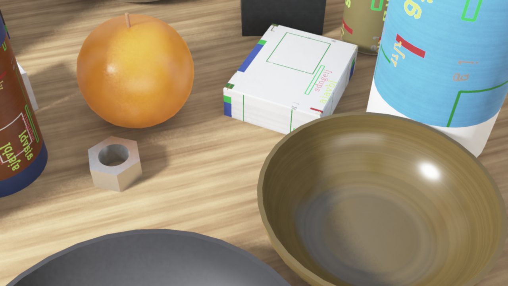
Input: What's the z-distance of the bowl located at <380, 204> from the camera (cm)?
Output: Roughly 37 cm.
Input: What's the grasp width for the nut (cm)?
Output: It measures about 3.2 cm.
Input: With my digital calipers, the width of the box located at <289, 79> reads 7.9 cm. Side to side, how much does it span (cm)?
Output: Using the given value, 7.9 cm.
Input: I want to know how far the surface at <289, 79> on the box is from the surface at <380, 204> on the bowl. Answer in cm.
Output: Straight line: 11.4 cm.
